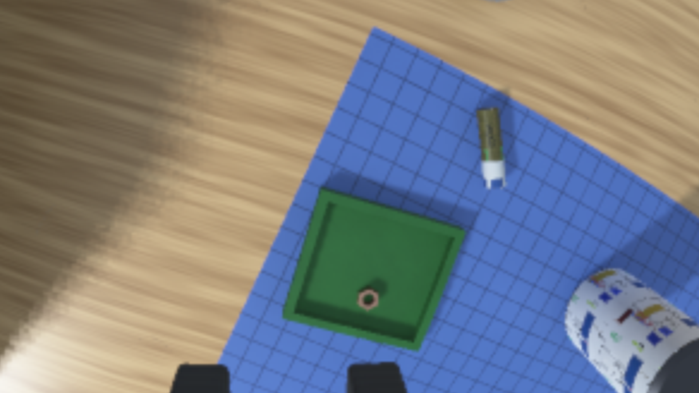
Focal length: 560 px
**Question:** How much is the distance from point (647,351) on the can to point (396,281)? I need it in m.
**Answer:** 0.167m

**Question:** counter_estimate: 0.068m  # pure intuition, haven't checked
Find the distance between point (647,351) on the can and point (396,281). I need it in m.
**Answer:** roughly 0.167m

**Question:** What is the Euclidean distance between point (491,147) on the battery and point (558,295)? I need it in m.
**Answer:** Approximately 0.128m.

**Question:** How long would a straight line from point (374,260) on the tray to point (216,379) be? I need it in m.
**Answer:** Approximately 0.273m.

